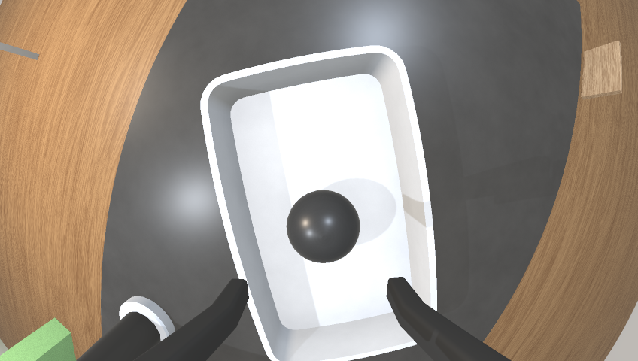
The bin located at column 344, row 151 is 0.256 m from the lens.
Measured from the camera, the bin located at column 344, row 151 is 0.256 m away.
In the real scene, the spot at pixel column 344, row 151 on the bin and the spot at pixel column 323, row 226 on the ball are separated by 0.088 m, point to point.
